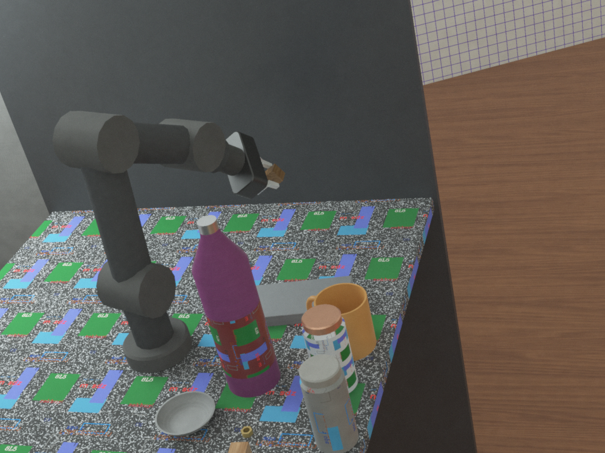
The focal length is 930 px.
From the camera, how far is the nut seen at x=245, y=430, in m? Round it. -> 1.4 meters
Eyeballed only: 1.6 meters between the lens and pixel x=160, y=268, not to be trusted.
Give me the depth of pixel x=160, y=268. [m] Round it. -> 1.5 meters
